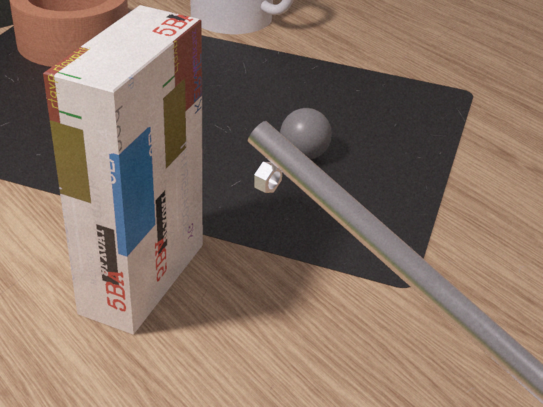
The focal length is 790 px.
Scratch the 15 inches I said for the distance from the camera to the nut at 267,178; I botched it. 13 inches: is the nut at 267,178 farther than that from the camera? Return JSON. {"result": false}
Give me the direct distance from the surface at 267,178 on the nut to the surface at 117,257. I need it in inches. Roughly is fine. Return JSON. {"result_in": 7}
